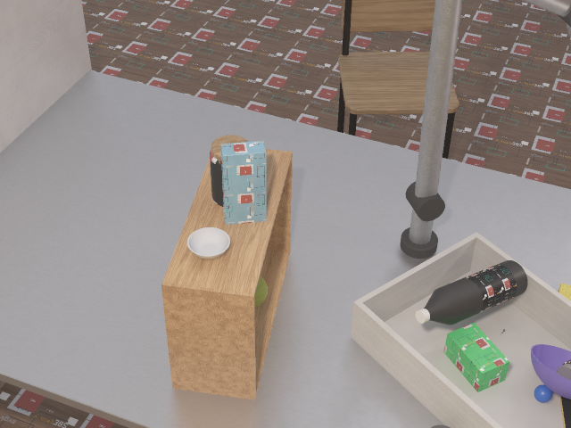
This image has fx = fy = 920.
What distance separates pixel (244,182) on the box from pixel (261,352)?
about 1.5 feet
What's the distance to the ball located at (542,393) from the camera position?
about 6.6 feet
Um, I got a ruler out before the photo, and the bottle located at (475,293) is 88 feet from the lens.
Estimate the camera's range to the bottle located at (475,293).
That 88 feet doesn't fit this picture. I'd estimate 6.8 feet.
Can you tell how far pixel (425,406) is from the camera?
about 6.6 feet
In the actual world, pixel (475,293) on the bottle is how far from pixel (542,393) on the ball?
about 0.9 feet
